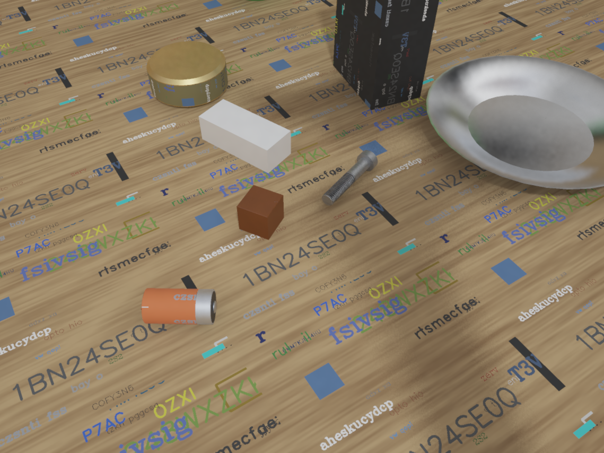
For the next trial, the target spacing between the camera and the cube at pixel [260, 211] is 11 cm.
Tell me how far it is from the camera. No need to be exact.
45 cm
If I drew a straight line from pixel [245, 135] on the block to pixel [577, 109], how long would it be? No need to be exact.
35 cm
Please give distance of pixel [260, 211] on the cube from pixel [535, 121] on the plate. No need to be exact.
32 cm
